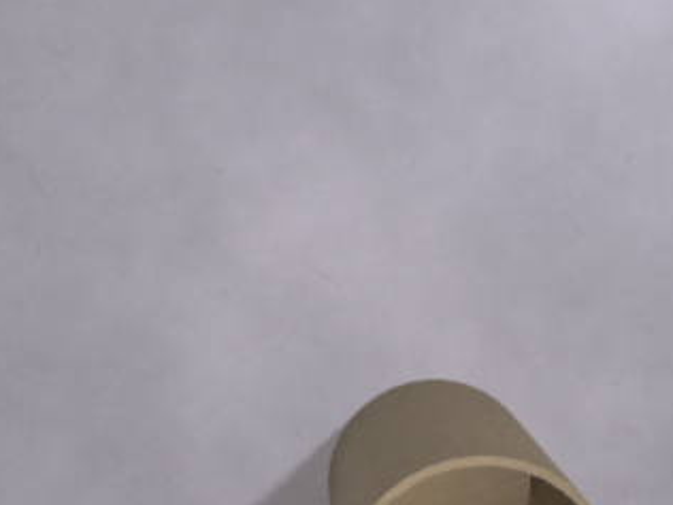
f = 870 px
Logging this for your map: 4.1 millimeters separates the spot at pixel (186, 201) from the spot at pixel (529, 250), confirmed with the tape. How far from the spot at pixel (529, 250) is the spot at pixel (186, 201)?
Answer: I think there's been a mix-up: it looks like 140 millimeters, not 4.1 millimeters.
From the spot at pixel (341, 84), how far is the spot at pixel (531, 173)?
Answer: 84 millimeters
